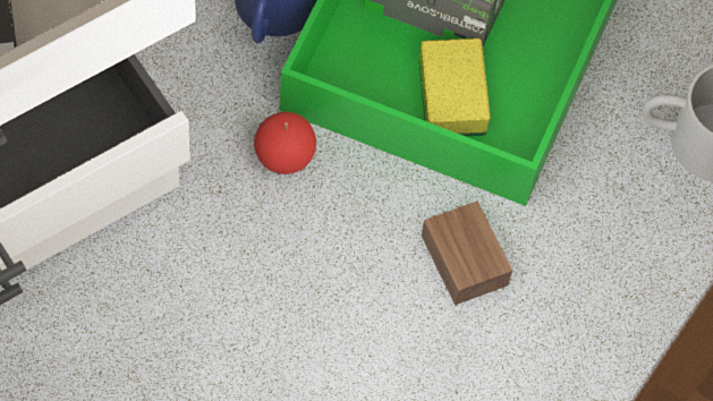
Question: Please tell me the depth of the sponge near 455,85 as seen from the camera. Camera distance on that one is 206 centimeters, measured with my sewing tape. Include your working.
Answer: Distance from the camera = 206.0 cm (from the question)
Answer: 206.0 cm
